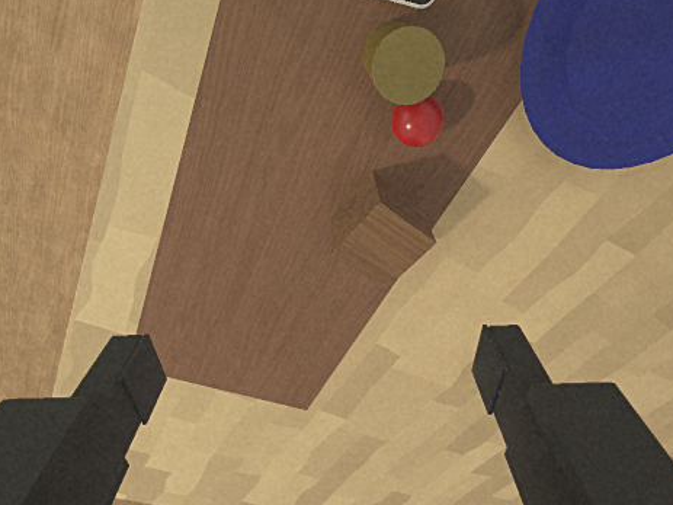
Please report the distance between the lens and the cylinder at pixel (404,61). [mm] 204 millimetres.
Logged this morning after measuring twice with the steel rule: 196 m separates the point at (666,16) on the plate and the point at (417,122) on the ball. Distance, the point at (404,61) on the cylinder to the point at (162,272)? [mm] 310 millimetres.
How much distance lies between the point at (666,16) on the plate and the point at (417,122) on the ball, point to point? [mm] I think there's been a mix-up: it looks like 196 millimetres, not 196 m.
